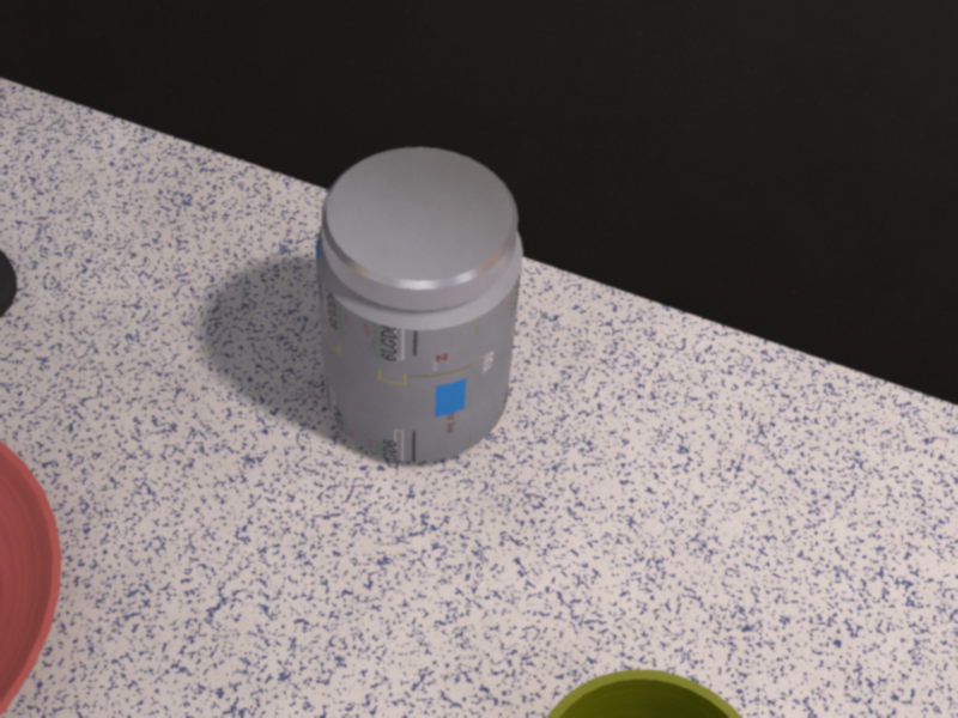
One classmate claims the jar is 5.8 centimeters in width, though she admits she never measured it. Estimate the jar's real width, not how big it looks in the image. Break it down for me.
Depth ≈ 47.9 cm
Edge pixels: (318, 294), (515, 314)
Size in pixels = √((515 - 318)² + (314 - 294)²) = 198 px
Focal length ≈ 1330 px
True size = depth · size in pixels / focal length = 47.9 · 198 / 1330 = 7.1 cm
